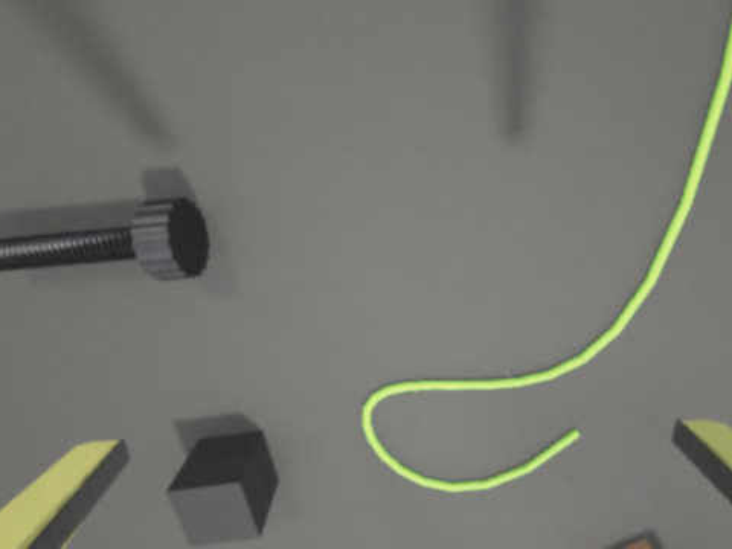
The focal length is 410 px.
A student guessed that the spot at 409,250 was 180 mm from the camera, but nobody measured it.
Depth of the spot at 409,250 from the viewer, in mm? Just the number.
161

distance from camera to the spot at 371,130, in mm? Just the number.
147

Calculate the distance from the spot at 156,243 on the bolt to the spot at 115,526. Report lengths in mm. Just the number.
176

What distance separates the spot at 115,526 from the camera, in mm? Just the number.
221

